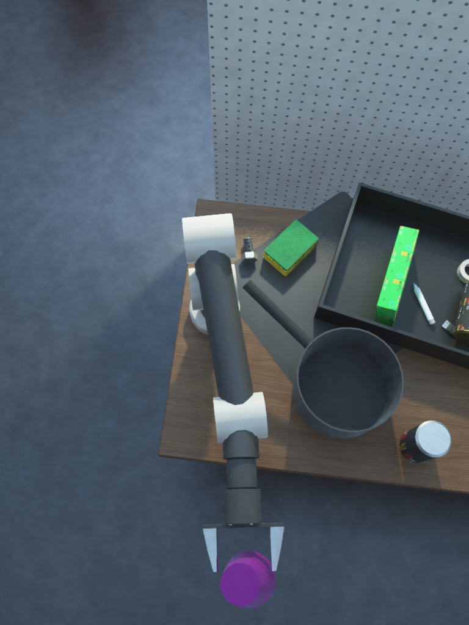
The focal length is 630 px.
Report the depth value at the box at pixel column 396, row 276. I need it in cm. 126.2 centimeters
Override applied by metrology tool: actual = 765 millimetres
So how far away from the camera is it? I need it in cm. 76.5 centimeters
